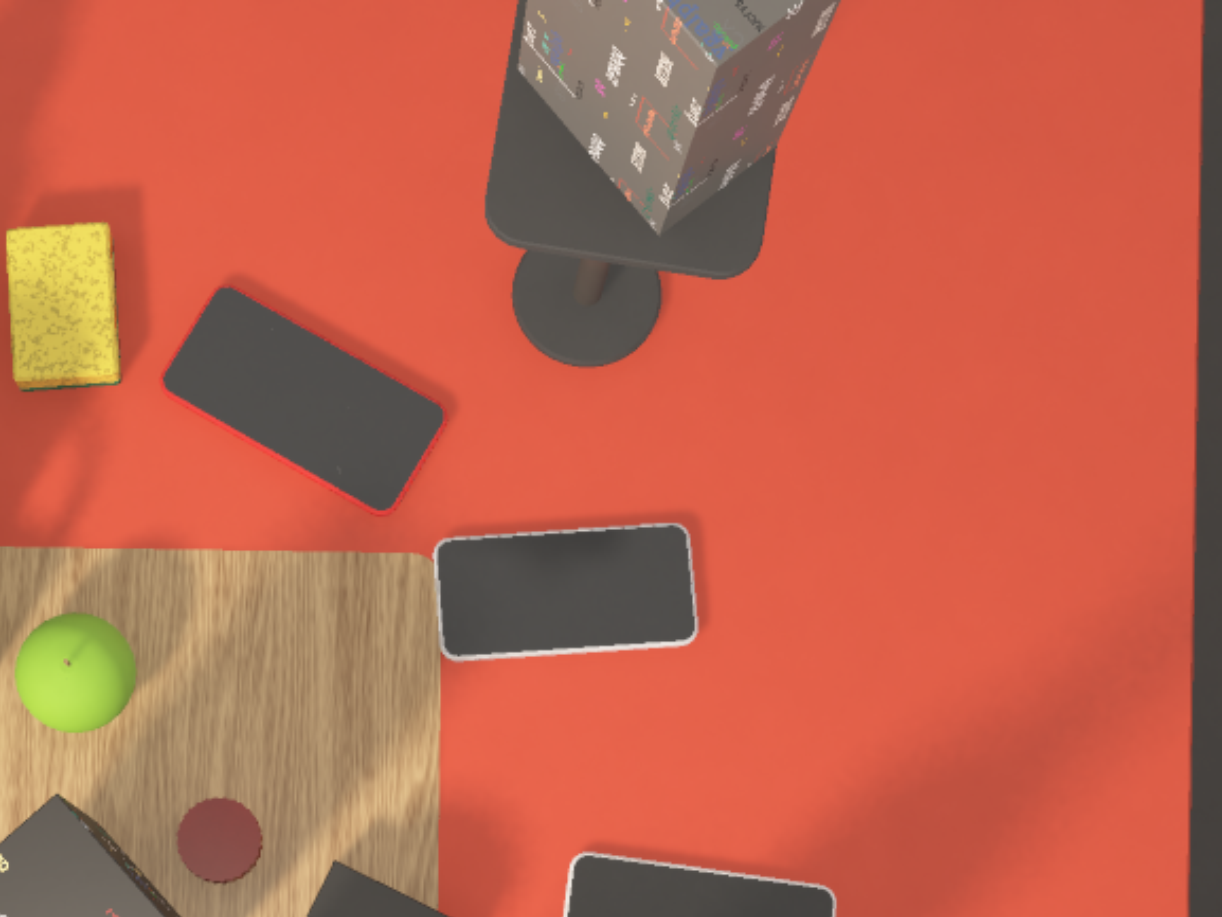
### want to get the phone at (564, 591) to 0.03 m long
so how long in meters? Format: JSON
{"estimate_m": 0.14}

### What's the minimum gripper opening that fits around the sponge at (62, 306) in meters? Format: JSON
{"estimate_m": 0.06}

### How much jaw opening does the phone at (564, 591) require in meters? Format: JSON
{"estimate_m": 0.07}

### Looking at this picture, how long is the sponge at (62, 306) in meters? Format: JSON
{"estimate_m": 0.09}

